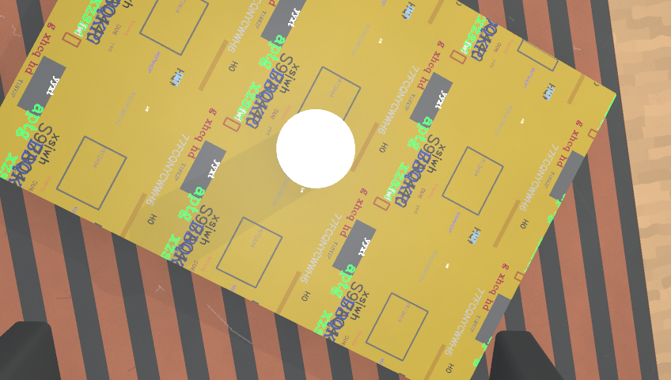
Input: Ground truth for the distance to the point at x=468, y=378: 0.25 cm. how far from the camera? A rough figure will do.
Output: That 0.25 cm doesn't fit this picture. I'd estimate 0.25 m.
